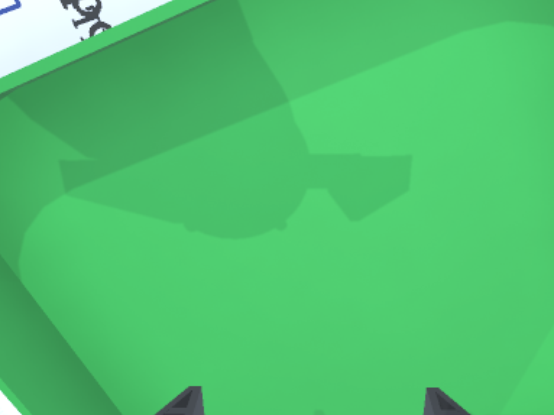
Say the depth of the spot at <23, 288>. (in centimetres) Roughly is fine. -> 24 centimetres or so.
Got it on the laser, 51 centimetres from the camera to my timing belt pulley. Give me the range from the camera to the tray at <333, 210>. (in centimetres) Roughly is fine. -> Its depth is about 22 centimetres.
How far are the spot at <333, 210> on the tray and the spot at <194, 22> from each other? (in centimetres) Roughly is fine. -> The distance is about 9 centimetres.
